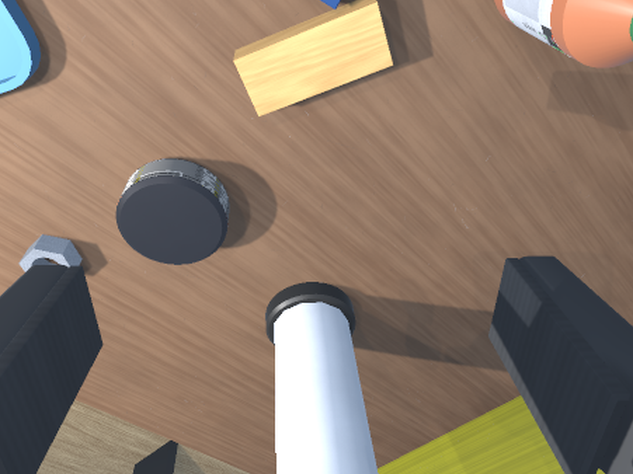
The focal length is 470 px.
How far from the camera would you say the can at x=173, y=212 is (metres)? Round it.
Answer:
0.36 m
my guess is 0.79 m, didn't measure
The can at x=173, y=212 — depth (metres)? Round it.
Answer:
0.36 m
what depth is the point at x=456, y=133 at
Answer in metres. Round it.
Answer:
0.38 m
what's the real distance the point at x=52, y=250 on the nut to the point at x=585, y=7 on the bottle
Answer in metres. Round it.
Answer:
0.4 m
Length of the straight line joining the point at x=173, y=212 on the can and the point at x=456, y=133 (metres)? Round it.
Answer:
0.23 m
